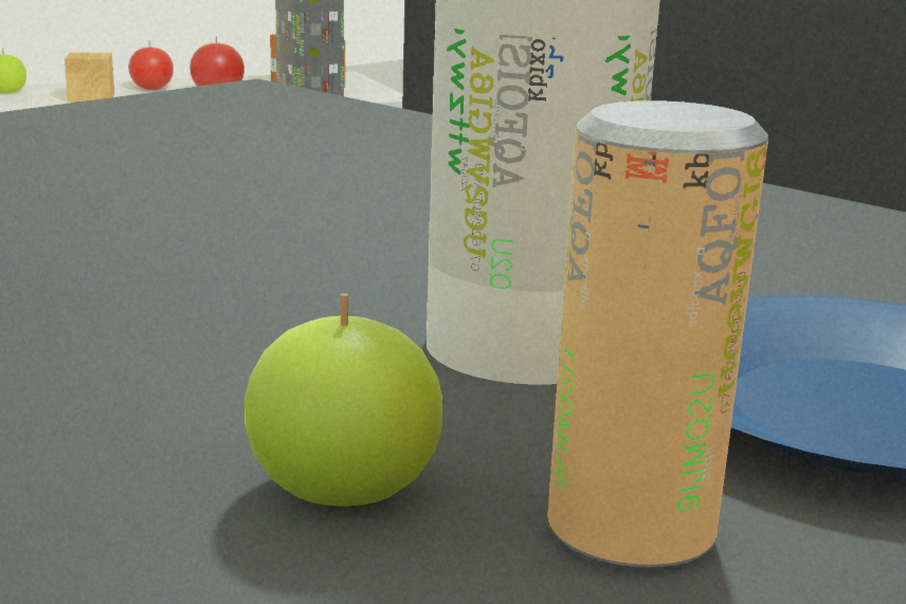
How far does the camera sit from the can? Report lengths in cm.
35.6

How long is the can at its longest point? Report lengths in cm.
13.8

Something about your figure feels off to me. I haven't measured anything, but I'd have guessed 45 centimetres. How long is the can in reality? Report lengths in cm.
13.8

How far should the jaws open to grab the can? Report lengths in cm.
5.1

